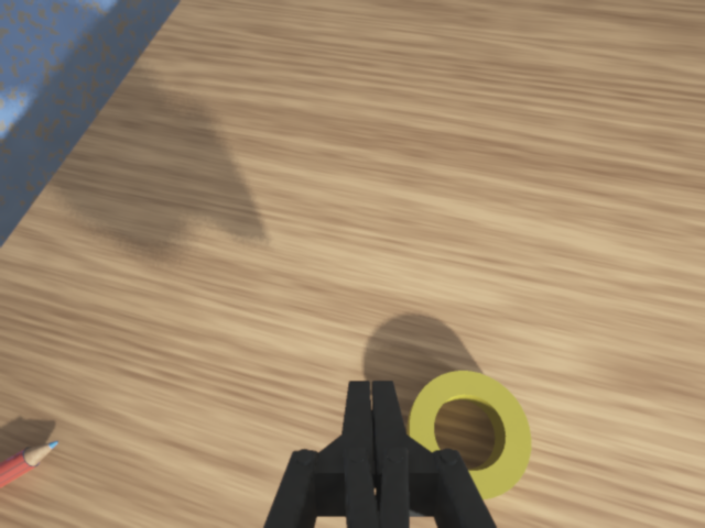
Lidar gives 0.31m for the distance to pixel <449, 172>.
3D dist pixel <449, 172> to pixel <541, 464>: 0.21m
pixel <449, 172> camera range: 0.31m
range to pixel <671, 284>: 0.26m
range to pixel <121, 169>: 0.33m
